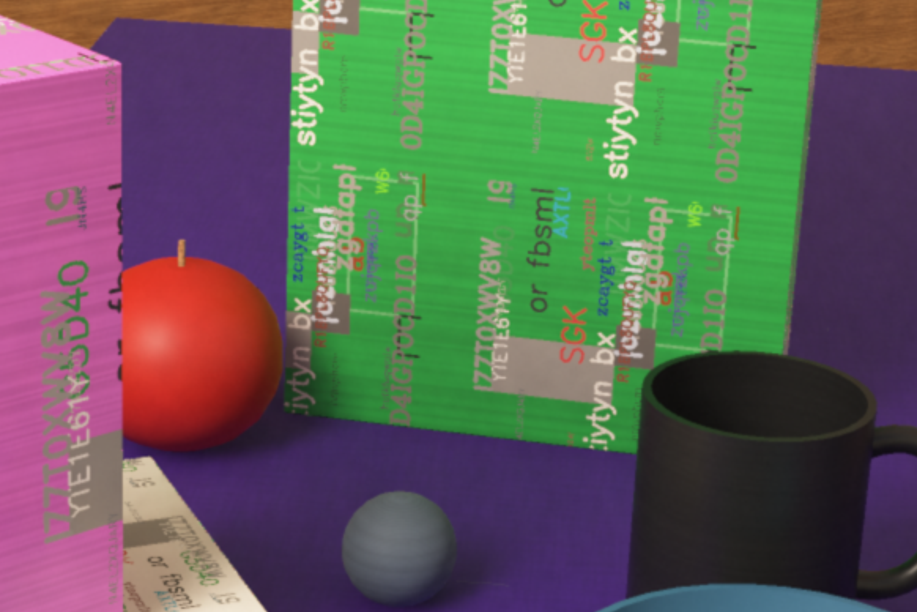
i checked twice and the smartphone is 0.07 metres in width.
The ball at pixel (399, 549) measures 0.039 metres across.
